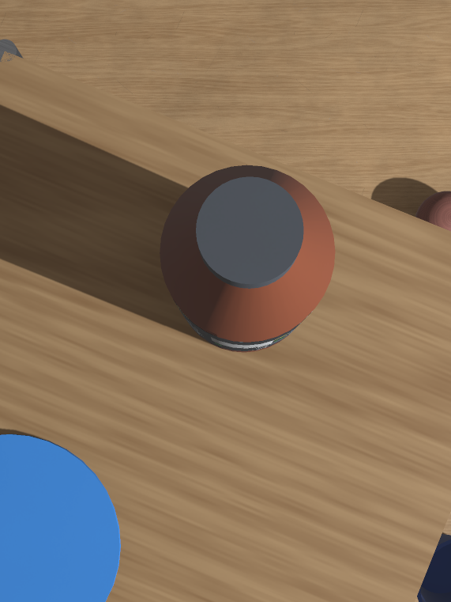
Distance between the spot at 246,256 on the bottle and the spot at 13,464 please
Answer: 19.2 cm
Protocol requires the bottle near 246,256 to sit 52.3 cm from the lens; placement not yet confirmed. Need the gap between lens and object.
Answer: 30.5 cm
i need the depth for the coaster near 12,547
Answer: 45 cm
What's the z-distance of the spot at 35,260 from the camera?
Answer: 46.4 cm
